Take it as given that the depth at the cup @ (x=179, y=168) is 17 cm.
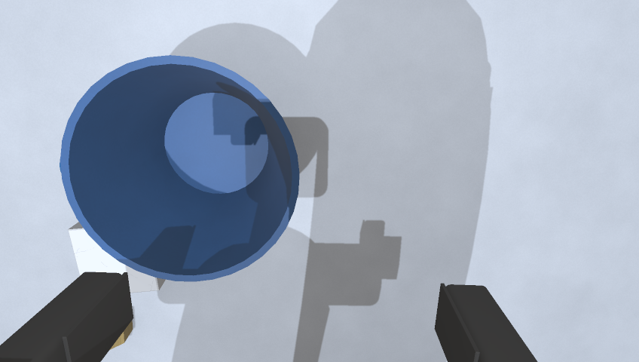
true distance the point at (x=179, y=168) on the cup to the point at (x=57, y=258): 7 cm
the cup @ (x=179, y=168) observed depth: 17 cm
